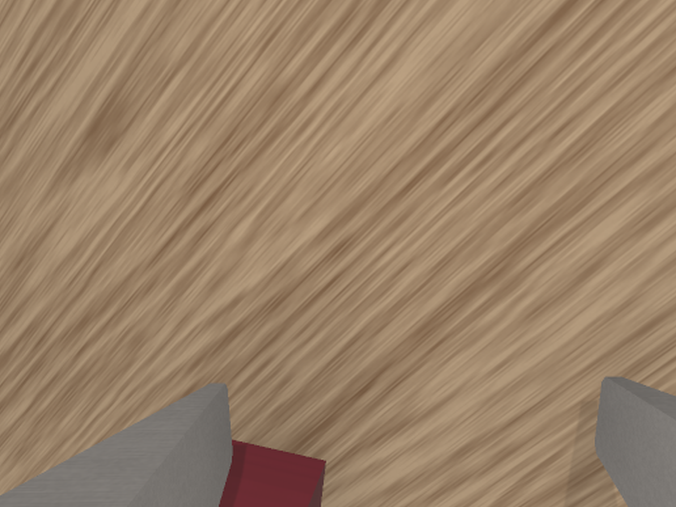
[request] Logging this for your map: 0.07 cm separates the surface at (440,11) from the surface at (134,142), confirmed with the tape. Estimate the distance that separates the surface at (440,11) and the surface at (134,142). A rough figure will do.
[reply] I think there's been a mix-up: it looks like 0.07m, not 0.07 cm.
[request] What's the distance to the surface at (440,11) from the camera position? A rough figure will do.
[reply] 0.09m
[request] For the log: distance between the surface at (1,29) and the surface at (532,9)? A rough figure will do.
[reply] 0.11m
